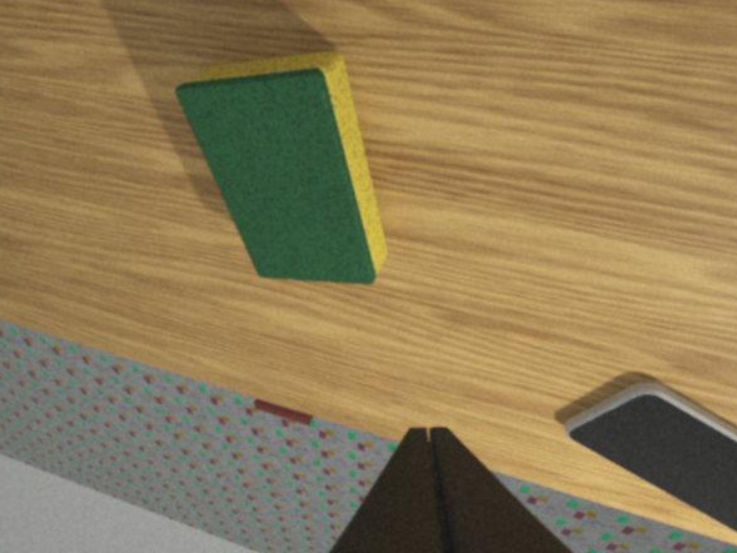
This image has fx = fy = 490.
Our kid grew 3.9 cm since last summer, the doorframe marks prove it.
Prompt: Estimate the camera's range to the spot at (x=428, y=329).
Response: 29.5 cm

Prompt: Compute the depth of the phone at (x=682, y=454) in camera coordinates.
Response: 28.4 cm

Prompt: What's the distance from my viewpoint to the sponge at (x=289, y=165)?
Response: 21.3 cm

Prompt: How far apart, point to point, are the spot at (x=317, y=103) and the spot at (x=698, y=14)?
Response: 13 cm

